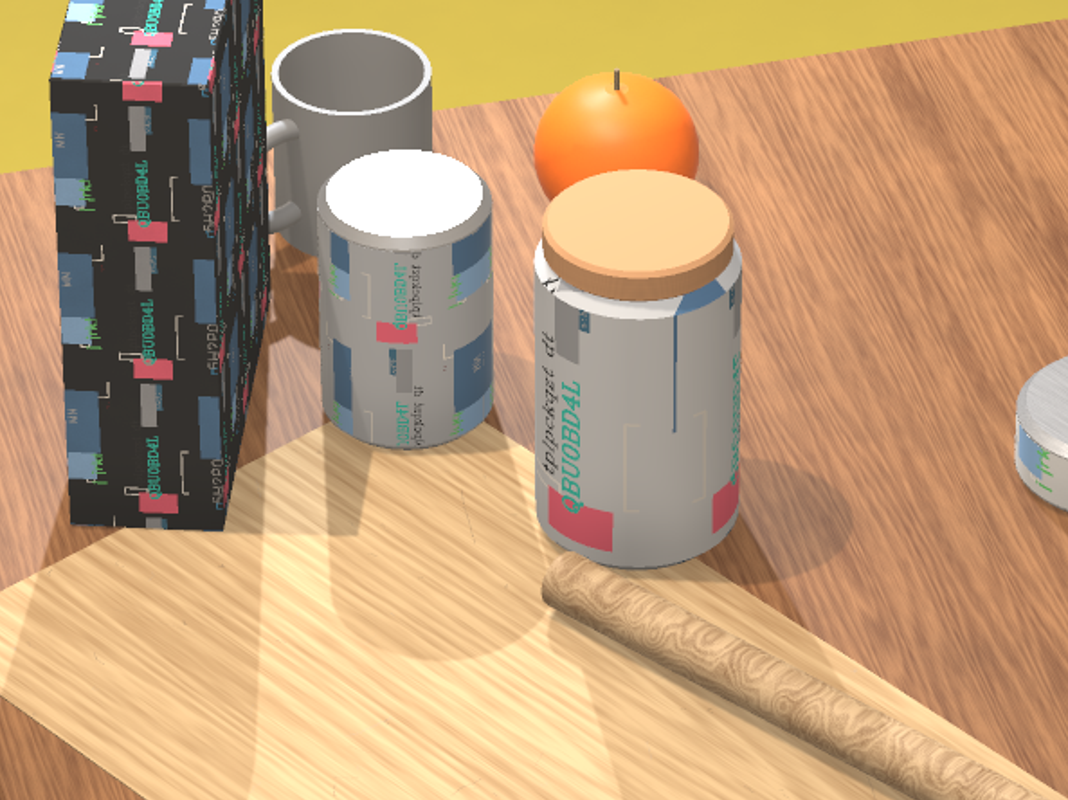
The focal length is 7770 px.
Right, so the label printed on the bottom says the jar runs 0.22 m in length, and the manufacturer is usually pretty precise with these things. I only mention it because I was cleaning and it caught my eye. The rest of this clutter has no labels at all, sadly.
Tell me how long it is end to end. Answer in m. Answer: 0.22
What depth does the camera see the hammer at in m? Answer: 4.09
